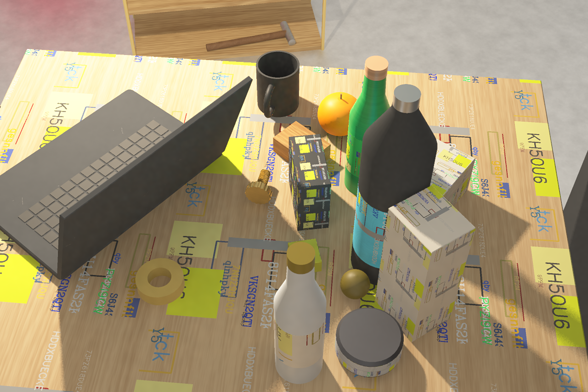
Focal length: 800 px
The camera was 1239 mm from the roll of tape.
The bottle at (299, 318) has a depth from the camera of 1035 mm.
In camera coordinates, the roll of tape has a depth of 1239 mm.
